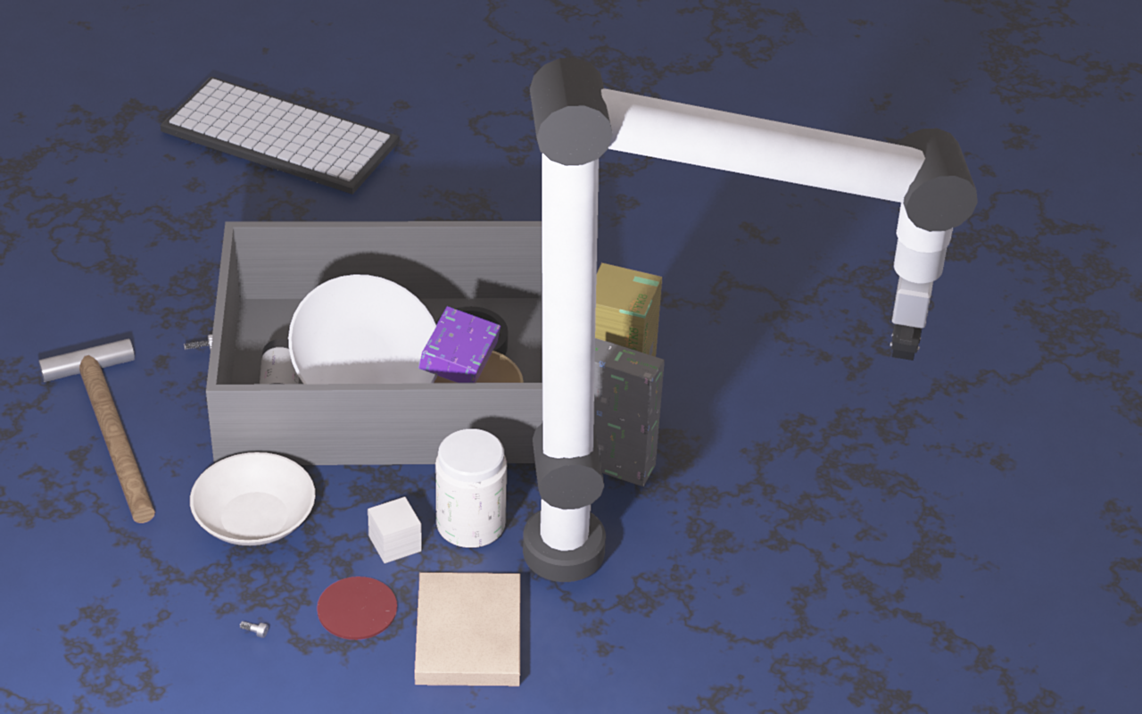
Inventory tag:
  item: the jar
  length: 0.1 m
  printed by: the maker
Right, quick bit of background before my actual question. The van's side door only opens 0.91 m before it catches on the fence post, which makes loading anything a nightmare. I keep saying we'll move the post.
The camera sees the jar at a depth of 1.77 m.
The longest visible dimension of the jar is 0.1 m.
